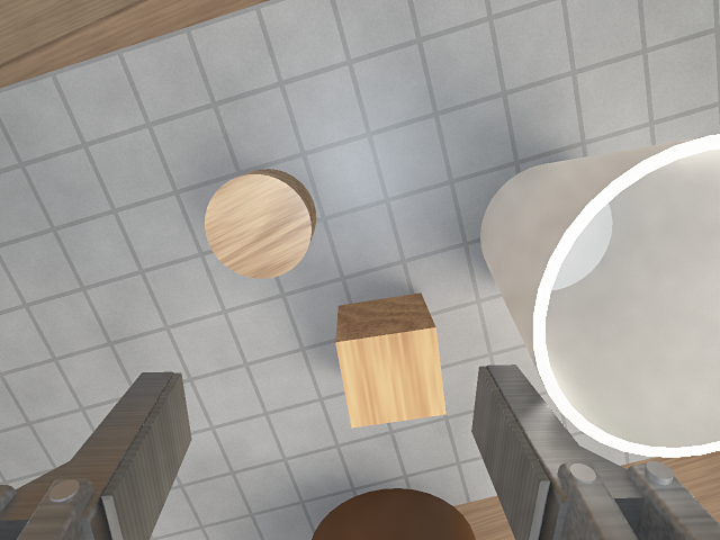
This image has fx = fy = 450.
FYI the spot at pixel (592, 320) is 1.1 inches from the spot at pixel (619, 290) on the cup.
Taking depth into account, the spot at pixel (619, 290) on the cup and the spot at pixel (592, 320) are 1.1 inches apart.
